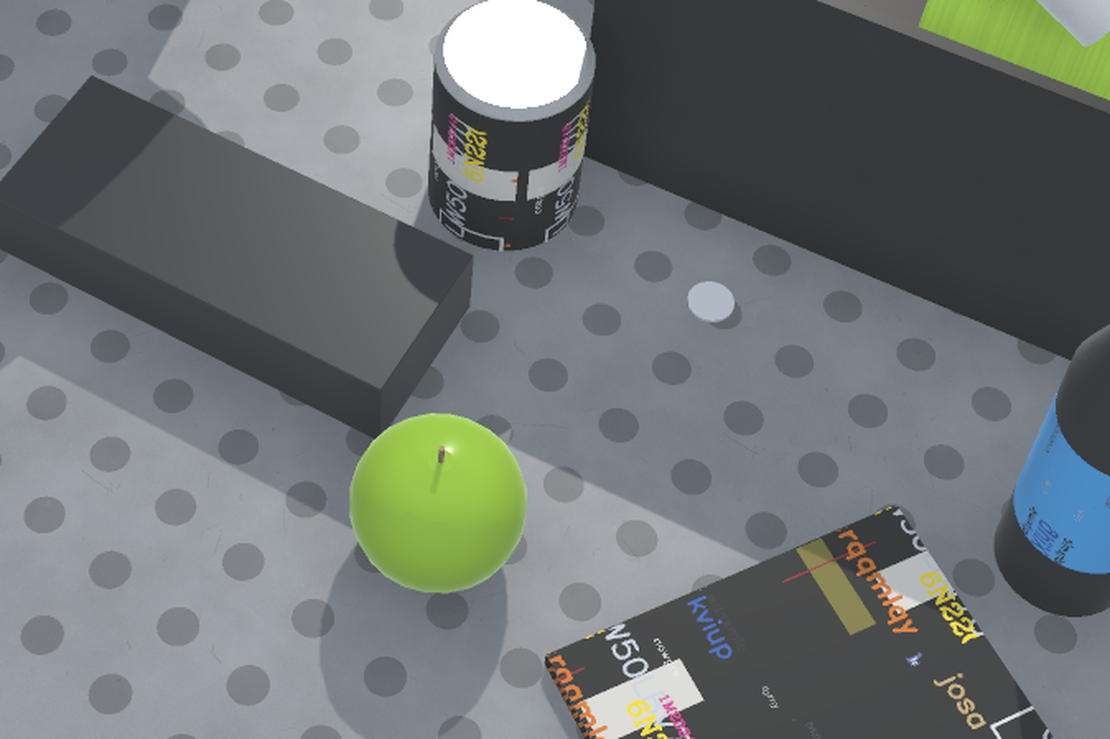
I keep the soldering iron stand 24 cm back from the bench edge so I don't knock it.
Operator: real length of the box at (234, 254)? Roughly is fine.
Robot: 22 cm.
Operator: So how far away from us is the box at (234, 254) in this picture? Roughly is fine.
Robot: 108 cm.
